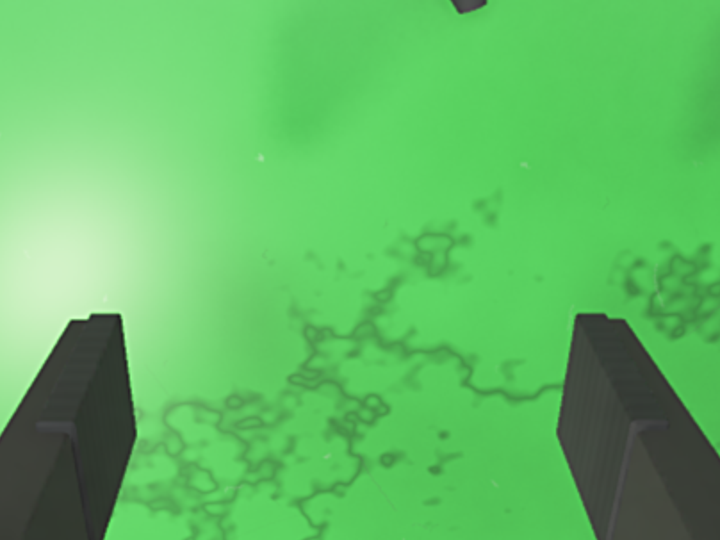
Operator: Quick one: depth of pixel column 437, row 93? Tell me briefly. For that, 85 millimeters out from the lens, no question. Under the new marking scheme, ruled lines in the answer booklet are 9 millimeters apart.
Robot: 85 millimeters.
